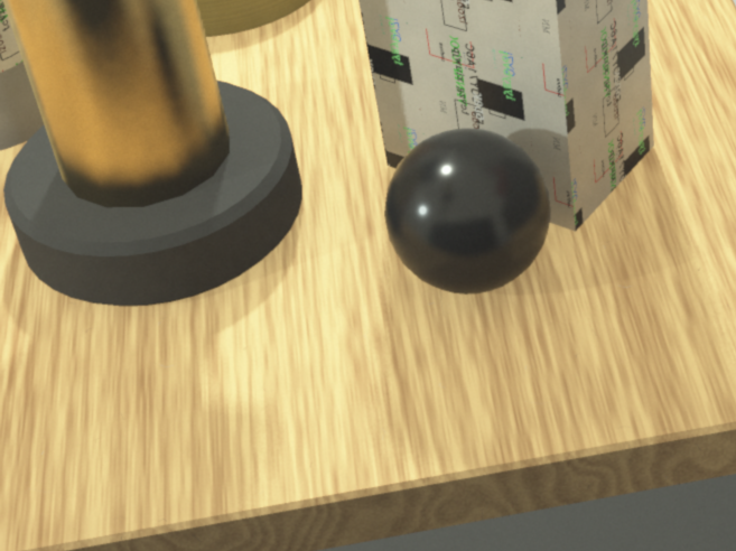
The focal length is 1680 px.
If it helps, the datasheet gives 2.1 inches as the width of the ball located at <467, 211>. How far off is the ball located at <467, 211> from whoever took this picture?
20.8 inches
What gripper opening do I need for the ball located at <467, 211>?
2.1 inches
